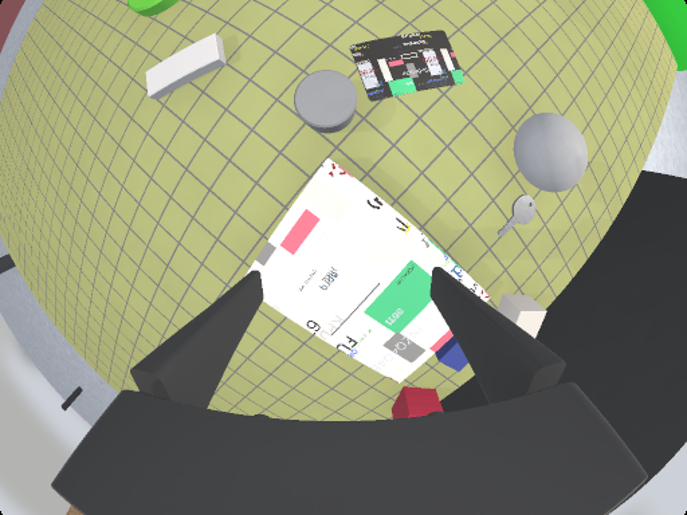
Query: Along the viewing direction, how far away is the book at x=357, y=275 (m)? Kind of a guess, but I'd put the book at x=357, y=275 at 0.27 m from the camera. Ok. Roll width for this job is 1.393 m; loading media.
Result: 0.198 m
